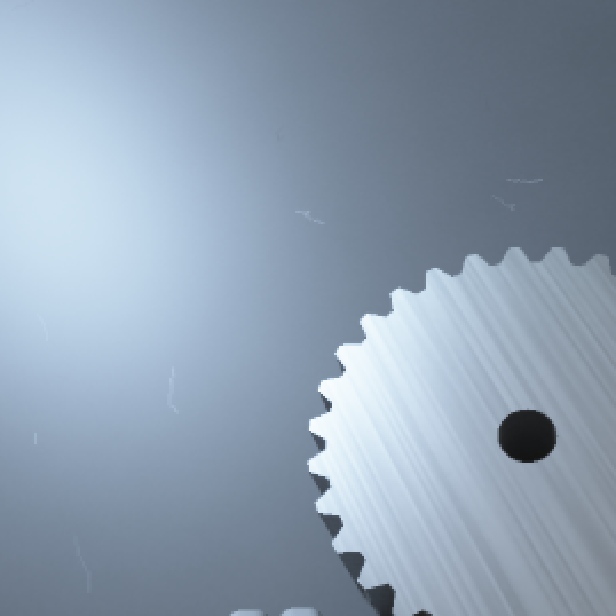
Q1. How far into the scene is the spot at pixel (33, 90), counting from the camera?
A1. 17.3 cm

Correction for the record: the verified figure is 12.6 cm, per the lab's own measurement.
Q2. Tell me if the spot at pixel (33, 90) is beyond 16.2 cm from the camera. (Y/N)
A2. N

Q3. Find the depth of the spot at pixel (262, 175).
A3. 11.2 cm

